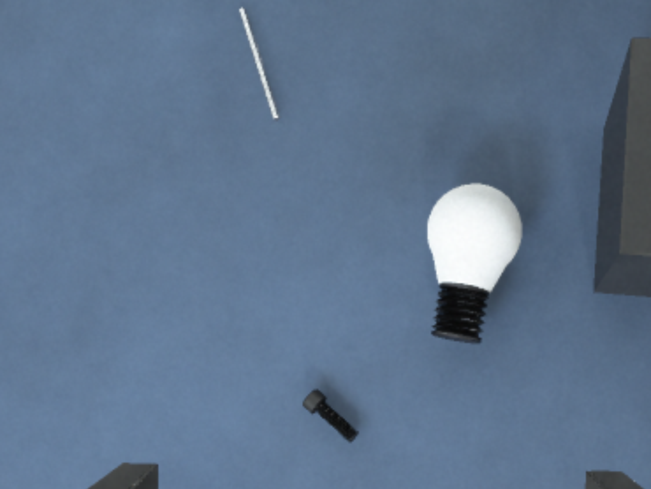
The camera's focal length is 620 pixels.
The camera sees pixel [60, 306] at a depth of 26.2 cm.
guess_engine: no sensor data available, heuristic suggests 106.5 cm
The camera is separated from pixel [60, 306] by 26.2 cm.
